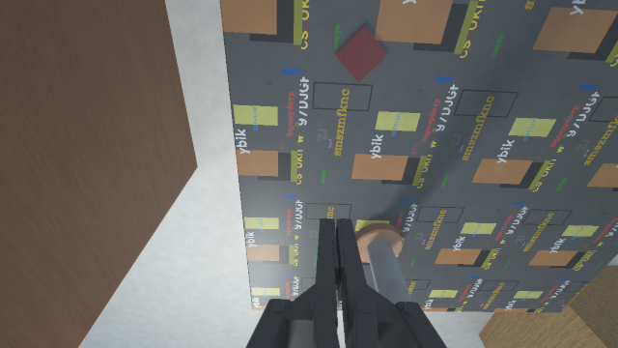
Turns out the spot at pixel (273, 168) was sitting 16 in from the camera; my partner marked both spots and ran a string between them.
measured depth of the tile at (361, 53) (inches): 12.6
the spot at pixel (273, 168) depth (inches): 16
